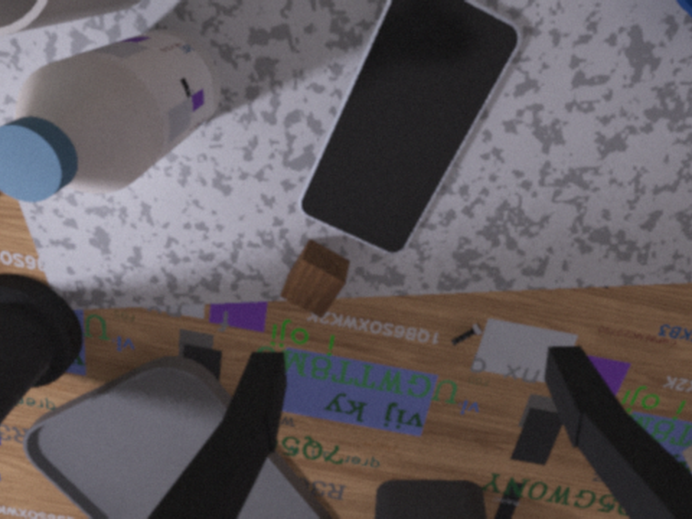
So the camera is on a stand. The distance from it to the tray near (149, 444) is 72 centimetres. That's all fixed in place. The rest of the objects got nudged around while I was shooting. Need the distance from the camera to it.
72 centimetres

